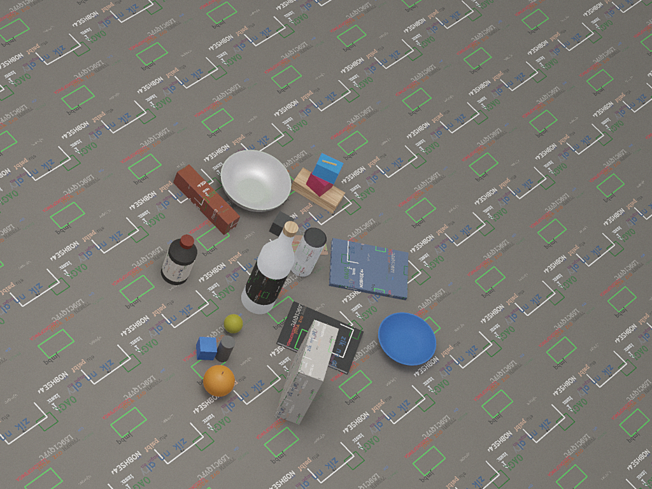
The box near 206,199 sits 4.39 meters from the camera.
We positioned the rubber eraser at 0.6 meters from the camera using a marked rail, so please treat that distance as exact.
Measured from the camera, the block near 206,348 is 4.18 meters away.
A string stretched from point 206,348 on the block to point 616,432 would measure 0.97 meters.
